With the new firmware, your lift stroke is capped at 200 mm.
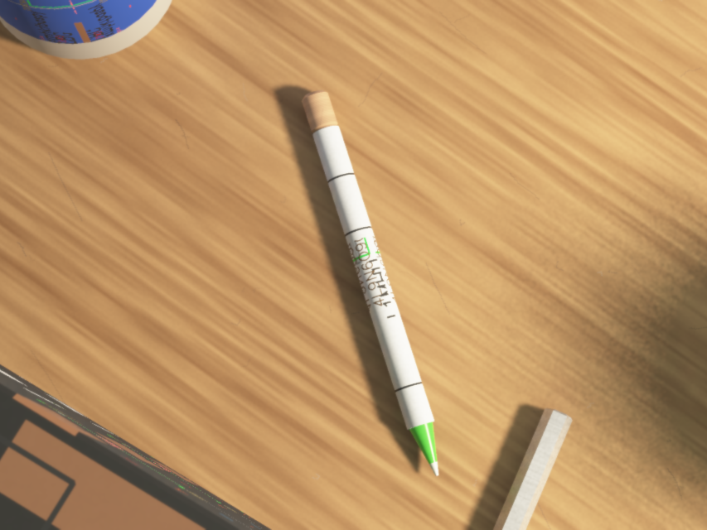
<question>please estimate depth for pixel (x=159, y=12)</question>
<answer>480 mm.</answer>
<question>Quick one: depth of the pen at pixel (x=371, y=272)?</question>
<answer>466 mm.</answer>
